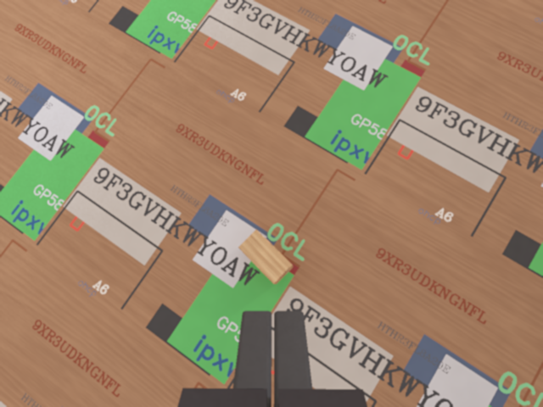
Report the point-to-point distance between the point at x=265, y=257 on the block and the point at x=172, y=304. 10.8 cm
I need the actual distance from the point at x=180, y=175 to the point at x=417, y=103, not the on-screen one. 25.2 cm
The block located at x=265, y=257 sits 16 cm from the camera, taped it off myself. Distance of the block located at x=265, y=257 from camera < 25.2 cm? yes
